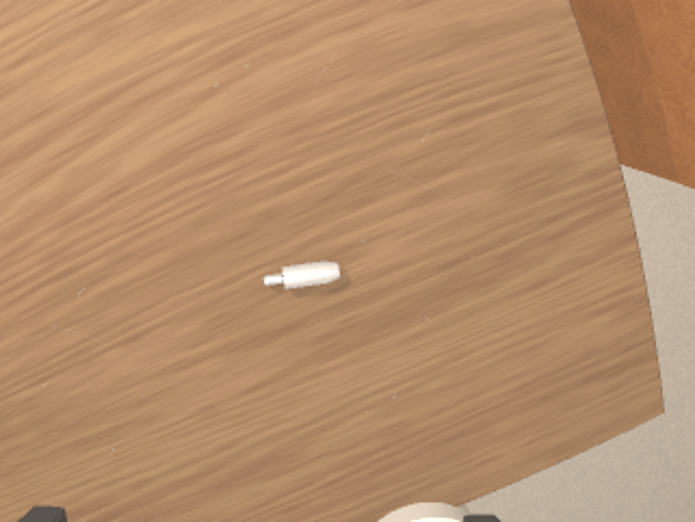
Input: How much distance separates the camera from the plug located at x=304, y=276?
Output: It's roughly 13.4 in from the lens.
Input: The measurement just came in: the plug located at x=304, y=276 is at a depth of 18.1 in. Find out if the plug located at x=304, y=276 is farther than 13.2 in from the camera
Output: Yes.
